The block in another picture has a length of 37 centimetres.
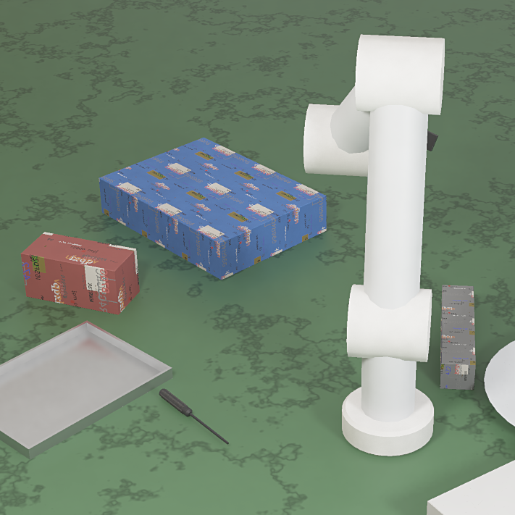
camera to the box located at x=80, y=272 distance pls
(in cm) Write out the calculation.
Real size ≈ 8.9 cm
Endpoints: (74, 305), (86, 240)
Size in the image = √((86 - 74)² + (305 - 240)²) = 66 px
Focal length ≈ 1420 px
Distance = focal length × real size / size in the image = 1420 × 8.9 / 66 = 191.5 cm
